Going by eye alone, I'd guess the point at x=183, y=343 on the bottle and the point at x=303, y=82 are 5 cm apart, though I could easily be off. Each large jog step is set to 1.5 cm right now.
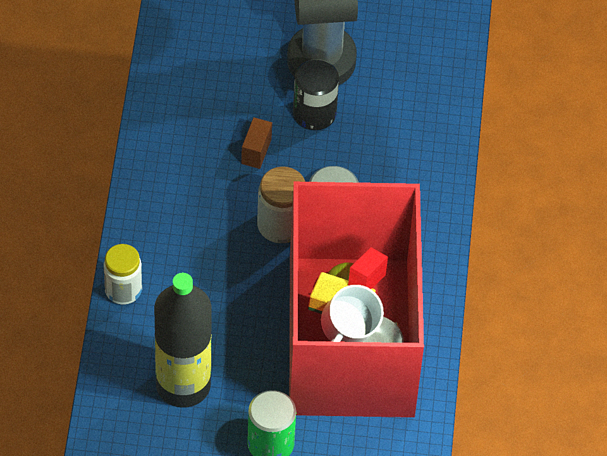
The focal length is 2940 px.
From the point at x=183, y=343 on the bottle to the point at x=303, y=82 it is 60 cm.
